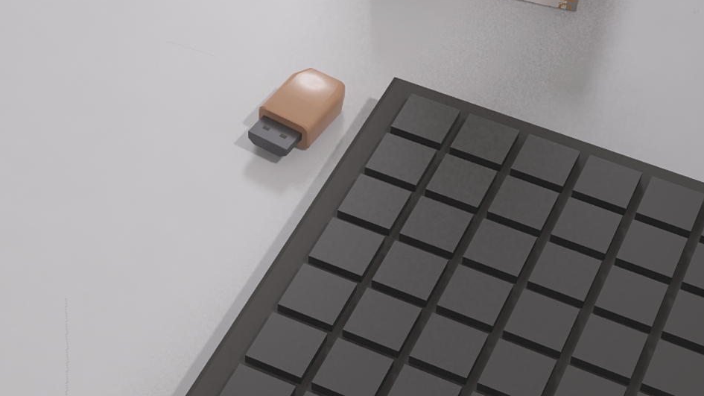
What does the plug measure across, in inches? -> 0.8
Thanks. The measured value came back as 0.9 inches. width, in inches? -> 0.9
